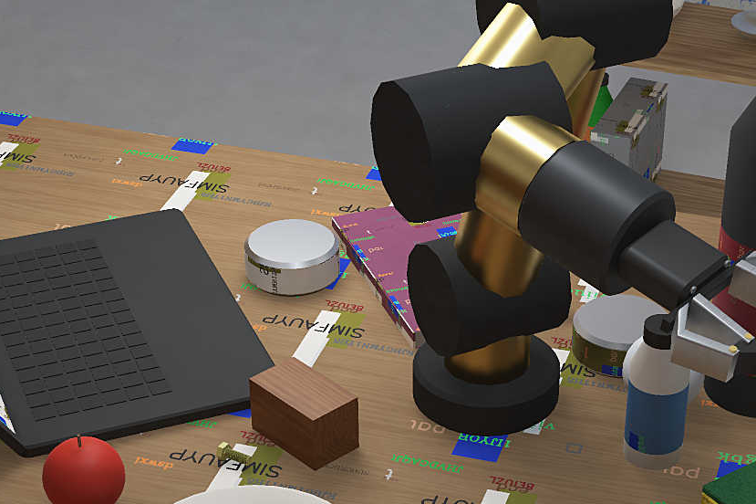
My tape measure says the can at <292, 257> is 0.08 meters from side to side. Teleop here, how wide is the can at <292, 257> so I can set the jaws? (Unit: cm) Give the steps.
Real span = 8.0 cm (your figure)
No estimate is needed, so the answer is 8.0 cm.
